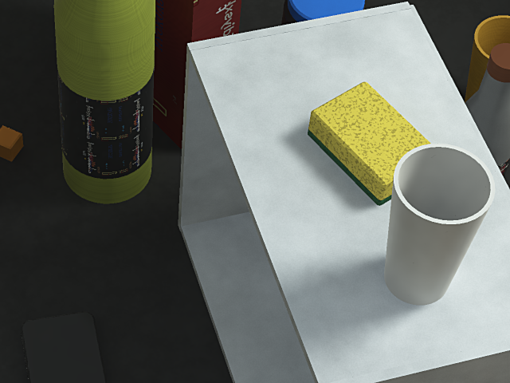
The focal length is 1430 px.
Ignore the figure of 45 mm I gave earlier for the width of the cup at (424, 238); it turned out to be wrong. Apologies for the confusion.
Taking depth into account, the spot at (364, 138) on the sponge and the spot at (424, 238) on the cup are 151 mm apart.
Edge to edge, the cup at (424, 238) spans 61 mm.
